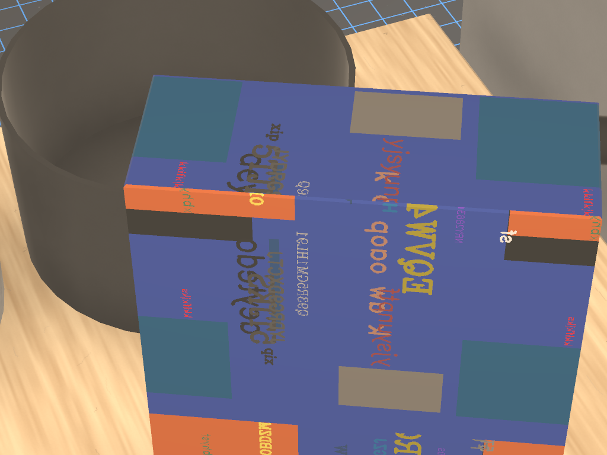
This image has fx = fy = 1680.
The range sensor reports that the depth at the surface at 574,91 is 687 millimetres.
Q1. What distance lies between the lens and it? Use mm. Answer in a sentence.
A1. You said it's 687 millimetres.

